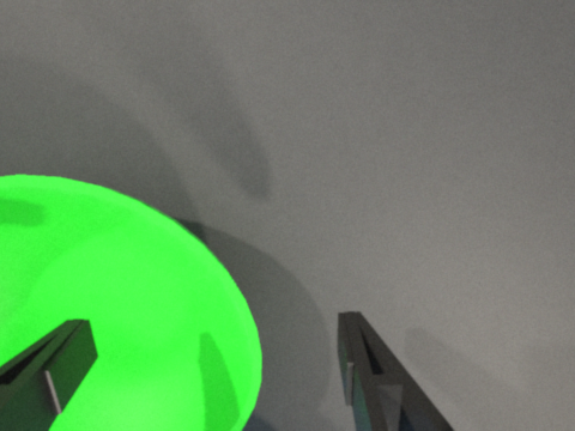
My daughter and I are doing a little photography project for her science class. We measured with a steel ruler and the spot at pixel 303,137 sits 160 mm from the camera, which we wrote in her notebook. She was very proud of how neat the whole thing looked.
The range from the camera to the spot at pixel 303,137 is 160 mm.
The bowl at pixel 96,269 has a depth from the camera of 180 mm.
